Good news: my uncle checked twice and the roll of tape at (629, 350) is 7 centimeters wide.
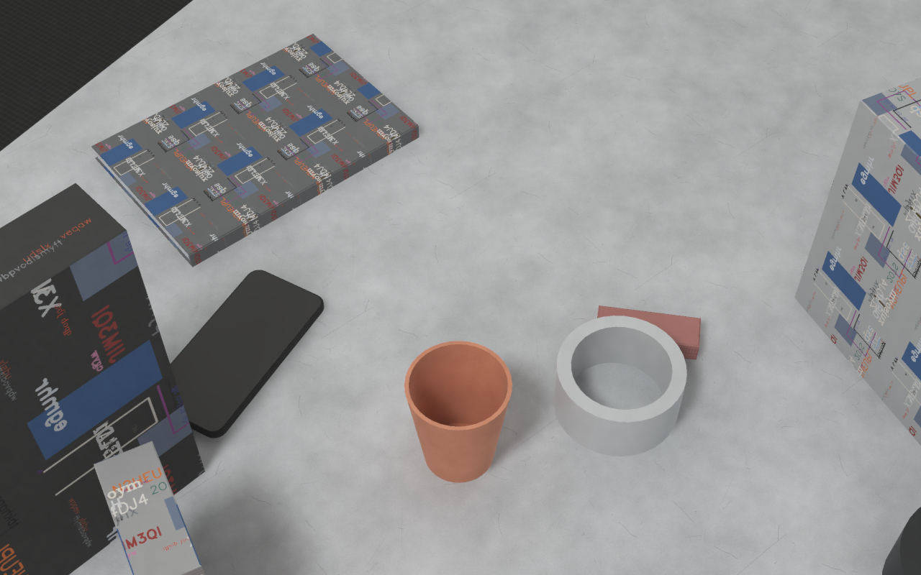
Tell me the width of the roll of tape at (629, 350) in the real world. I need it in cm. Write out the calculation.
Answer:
True span = 7.0 cm (your figure)
There's nothing to calculate: the width is 7.0 cm.
